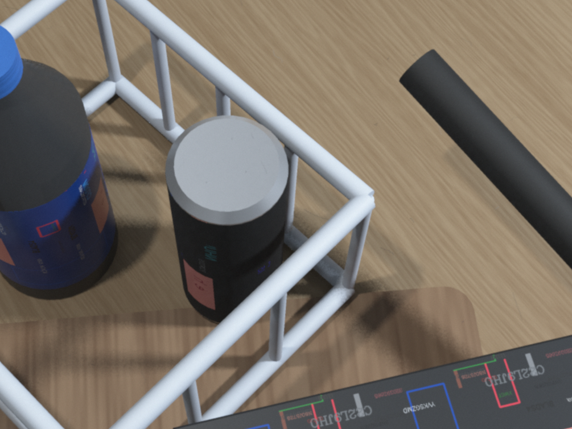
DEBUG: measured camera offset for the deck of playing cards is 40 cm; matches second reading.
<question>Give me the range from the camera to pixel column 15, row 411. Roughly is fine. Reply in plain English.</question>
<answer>Maybe 43 cm.</answer>
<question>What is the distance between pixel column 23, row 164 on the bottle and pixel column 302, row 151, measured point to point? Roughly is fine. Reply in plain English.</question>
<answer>Roughly 12 cm.</answer>
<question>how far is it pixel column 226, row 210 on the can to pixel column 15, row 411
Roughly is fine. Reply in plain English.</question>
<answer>It comes to 12 cm.</answer>
